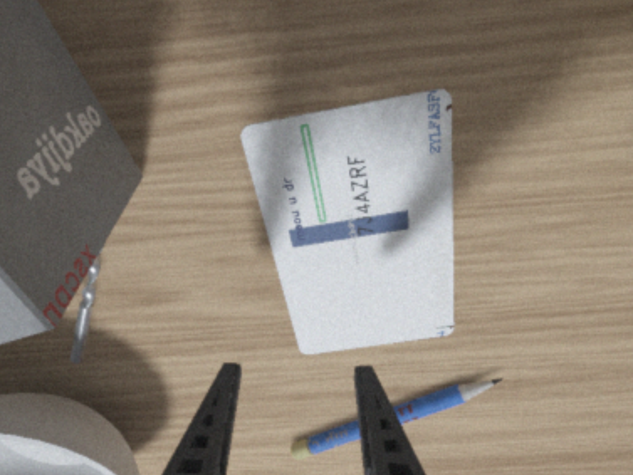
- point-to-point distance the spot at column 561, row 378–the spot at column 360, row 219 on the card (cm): 10.8
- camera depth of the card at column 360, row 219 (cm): 14.1
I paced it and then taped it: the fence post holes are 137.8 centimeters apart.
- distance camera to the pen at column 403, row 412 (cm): 18.4
